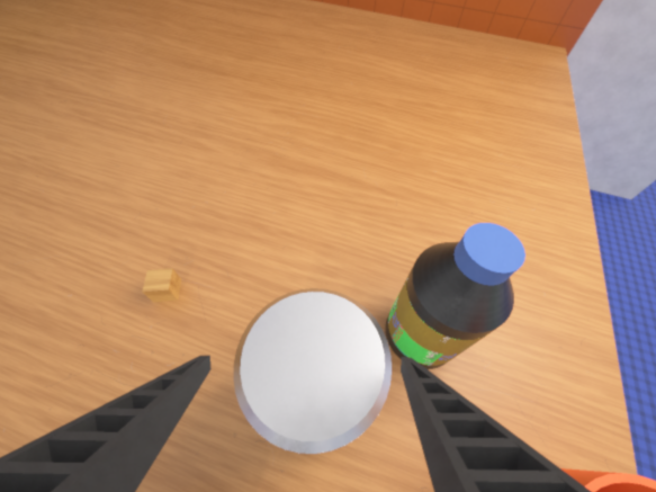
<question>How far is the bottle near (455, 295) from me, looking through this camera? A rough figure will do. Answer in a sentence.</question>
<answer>Seen from the camera, the bottle near (455, 295) lies at a depth of 16 centimeters.</answer>
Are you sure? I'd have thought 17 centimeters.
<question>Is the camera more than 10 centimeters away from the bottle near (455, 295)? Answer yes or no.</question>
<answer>Yes</answer>
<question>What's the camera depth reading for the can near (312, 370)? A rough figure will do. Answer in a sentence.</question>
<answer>In camera coordinates, the can near (312, 370) has a depth of 14 centimeters.</answer>
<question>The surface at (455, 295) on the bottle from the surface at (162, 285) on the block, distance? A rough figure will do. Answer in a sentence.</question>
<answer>Measured point to point, the surface at (455, 295) on the bottle and the surface at (162, 285) on the block are 23 centimeters apart.</answer>
